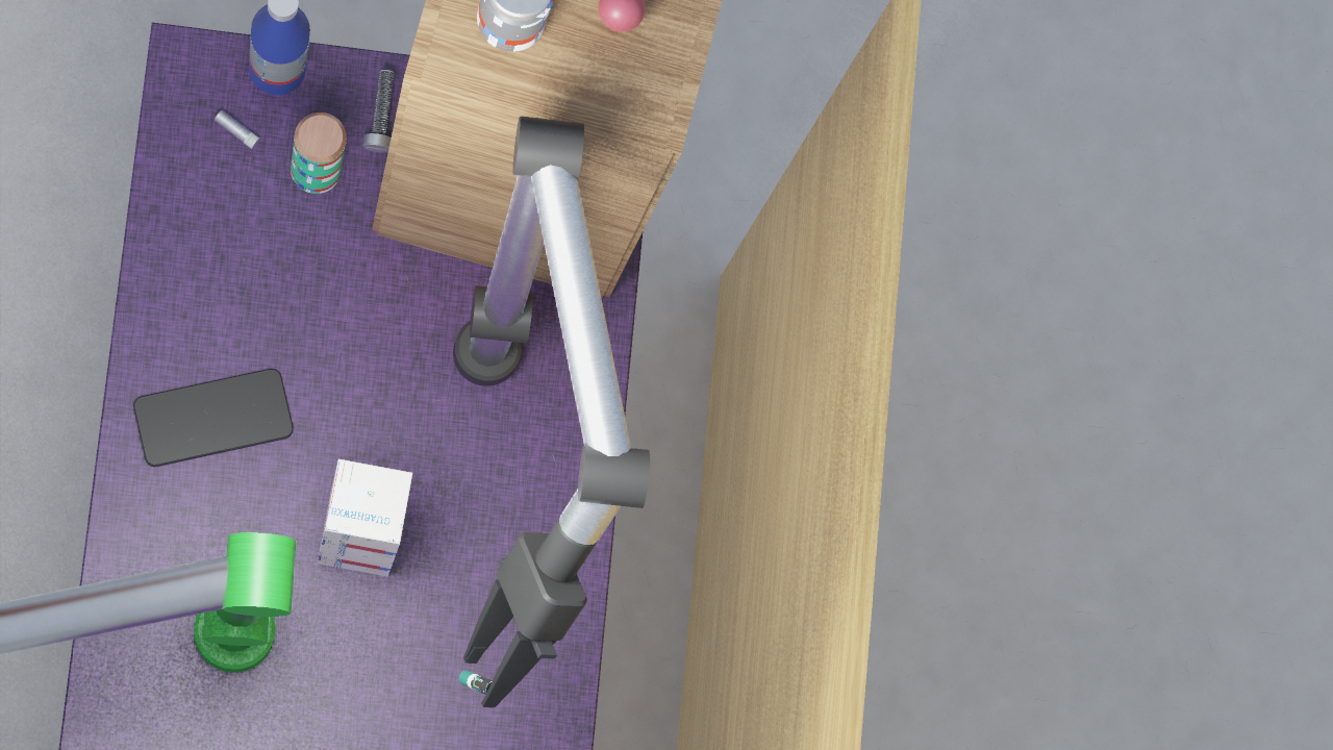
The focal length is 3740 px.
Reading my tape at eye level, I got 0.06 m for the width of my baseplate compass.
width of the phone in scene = 0.07 m.
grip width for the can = 0.05 m.
